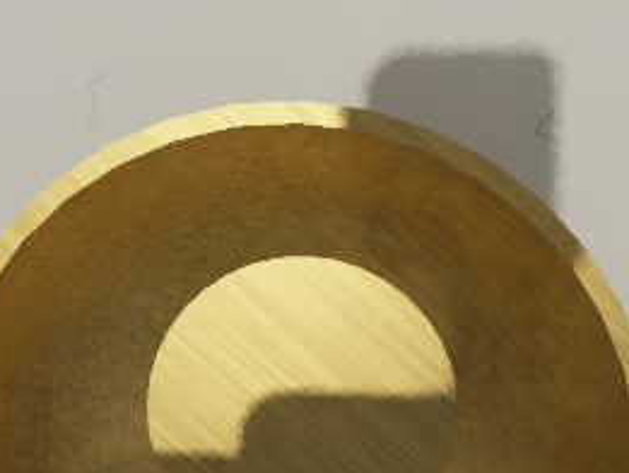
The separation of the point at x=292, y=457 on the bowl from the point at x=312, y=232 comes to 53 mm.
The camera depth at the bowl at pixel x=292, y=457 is 195 mm.
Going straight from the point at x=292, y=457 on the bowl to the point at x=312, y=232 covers 53 mm.
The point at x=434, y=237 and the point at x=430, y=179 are 19 mm apart.
